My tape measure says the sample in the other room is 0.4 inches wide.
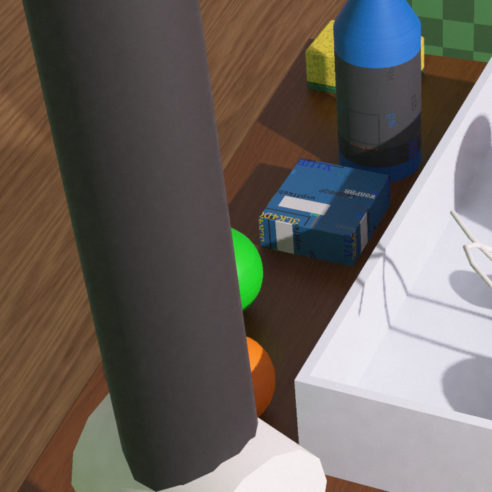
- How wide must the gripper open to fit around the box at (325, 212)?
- 3.2 inches wide.
